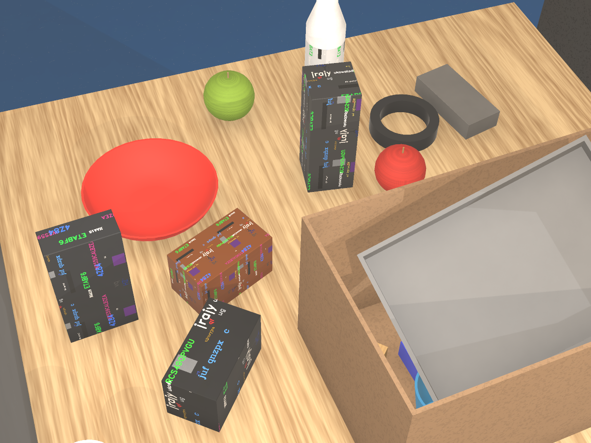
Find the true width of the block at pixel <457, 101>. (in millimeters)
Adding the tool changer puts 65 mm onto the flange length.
70 mm
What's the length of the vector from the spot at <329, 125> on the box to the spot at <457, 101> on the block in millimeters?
282 mm
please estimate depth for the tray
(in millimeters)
988 mm
